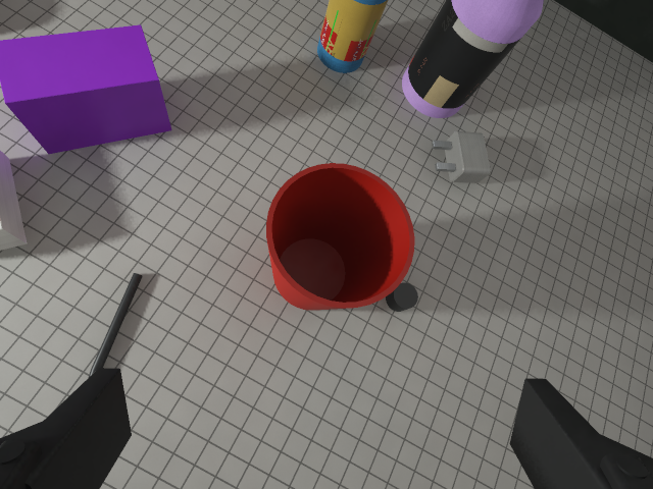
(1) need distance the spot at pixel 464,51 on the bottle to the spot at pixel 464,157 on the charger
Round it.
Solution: 8 cm
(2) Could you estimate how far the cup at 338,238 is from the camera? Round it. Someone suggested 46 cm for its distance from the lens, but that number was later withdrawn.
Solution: 29 cm
